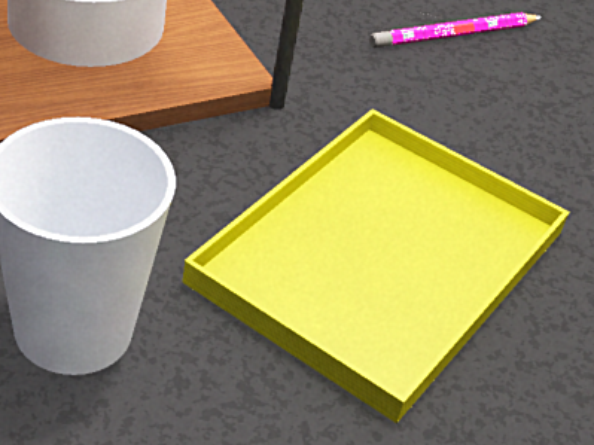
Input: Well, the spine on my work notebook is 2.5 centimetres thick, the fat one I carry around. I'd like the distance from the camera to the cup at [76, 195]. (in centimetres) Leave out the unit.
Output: 56.2
